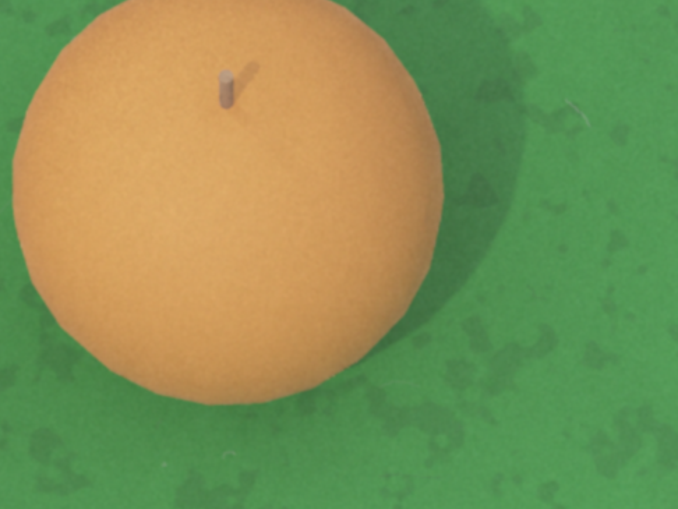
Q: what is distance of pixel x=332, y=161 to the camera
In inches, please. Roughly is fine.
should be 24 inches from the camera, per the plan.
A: 21
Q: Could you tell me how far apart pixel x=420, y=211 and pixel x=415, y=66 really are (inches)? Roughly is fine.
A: 3
